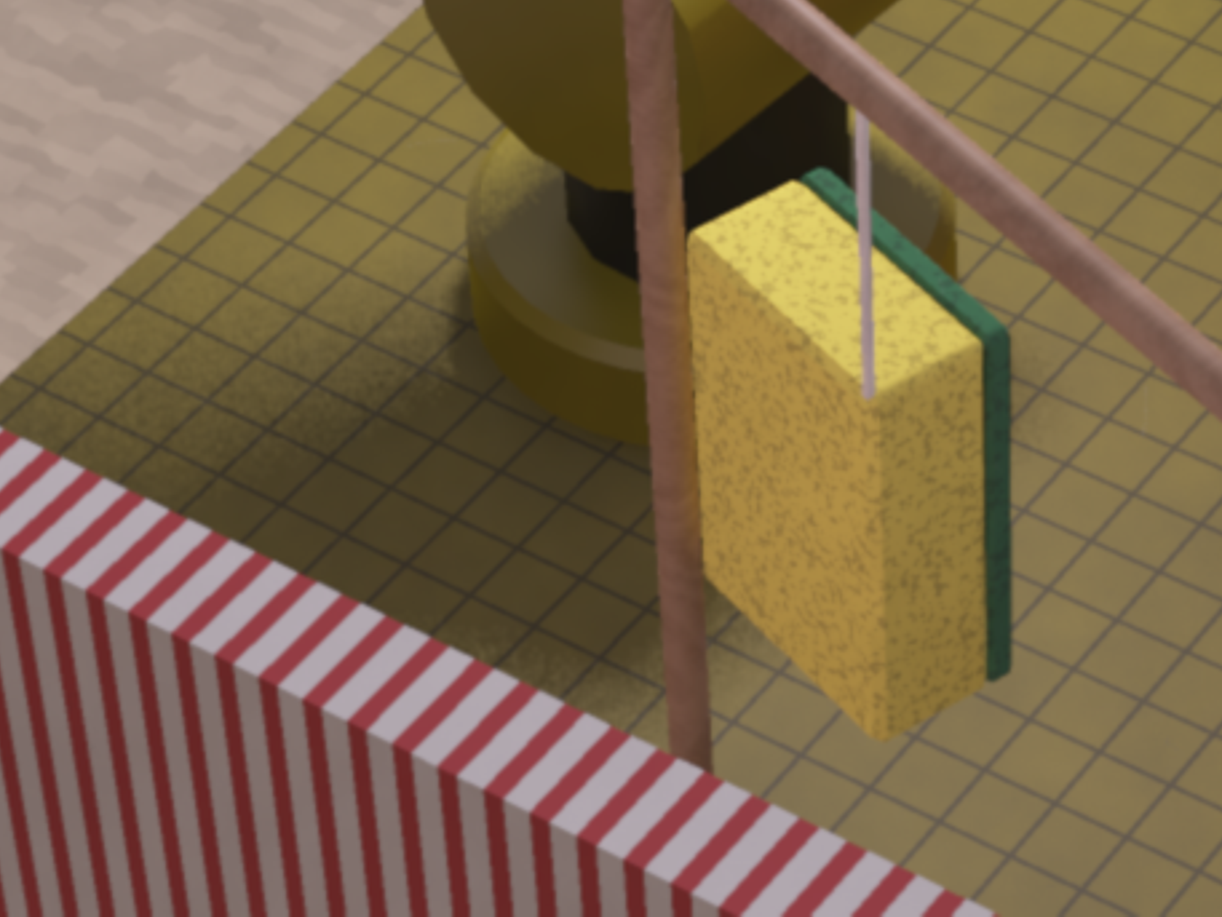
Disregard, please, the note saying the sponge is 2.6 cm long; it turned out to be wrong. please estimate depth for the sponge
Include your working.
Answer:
True size ≈ 11.3 cm
Edge pixels: (842, 187), (872, 737)
Size in pixels = √((872 - 842)² + (737 - 187)²) = 551 px
Focal length ≈ 5730 px
Distance from the camera = focal length · true size / size in pixels = 5730 · 11.3 / 551 = 117.5 cm
